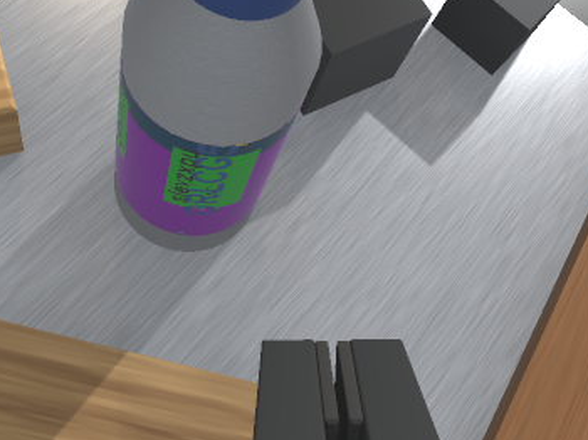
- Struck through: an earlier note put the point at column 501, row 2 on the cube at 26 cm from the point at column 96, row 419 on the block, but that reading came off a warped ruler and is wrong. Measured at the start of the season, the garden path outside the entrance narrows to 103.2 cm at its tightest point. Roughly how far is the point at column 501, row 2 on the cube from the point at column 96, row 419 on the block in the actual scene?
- 19.4 cm.
